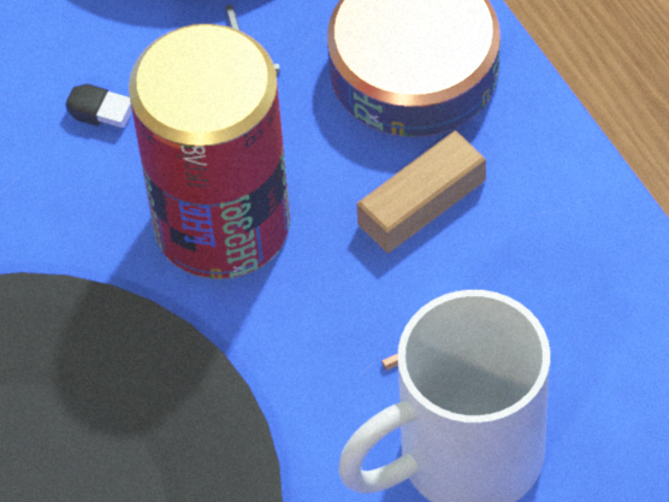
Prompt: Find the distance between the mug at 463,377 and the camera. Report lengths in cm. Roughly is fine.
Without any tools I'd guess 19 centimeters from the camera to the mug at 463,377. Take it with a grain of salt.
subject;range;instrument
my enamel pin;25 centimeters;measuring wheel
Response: 126 centimeters

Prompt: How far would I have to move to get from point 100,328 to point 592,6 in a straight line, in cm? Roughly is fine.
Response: 103 centimeters

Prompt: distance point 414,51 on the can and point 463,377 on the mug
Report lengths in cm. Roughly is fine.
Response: 17 centimeters

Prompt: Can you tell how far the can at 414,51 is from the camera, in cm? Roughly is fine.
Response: 133 centimeters

